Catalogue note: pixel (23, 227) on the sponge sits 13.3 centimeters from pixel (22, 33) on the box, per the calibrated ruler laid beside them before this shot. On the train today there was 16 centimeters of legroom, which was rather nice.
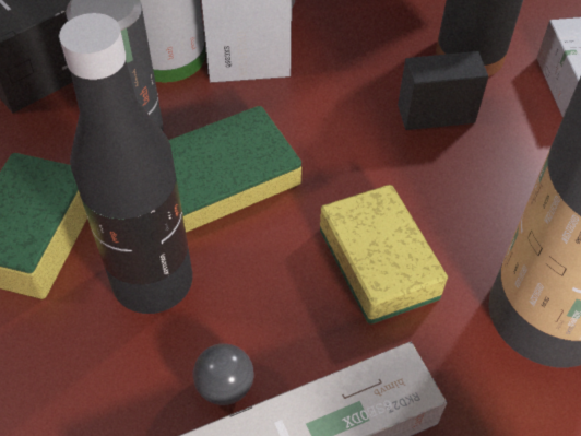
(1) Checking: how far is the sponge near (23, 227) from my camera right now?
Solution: 42.7 centimeters
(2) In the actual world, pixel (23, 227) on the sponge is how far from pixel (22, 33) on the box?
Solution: 13.3 centimeters
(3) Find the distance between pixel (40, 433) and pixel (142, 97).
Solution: 19.7 centimeters
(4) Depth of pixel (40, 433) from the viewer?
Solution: 39.1 centimeters
